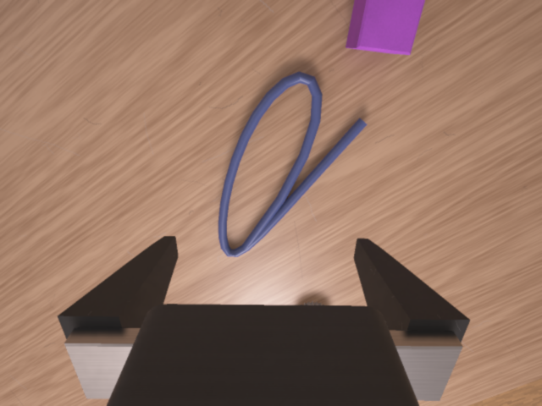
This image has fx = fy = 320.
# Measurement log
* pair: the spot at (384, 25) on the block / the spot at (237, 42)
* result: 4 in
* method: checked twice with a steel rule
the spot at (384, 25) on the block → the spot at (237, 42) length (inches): 4
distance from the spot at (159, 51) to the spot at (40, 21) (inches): 3
